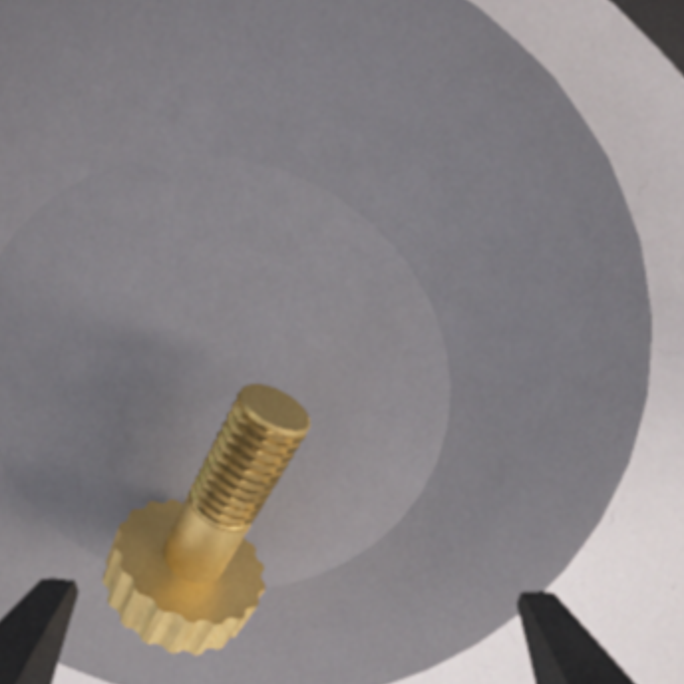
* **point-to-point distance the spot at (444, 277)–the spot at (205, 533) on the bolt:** 92 mm
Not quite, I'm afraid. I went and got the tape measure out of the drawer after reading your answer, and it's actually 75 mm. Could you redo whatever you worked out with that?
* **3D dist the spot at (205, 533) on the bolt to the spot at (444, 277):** 75 mm
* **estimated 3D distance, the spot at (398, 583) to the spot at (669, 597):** 117 mm
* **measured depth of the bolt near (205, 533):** 111 mm
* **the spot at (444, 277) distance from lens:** 119 mm
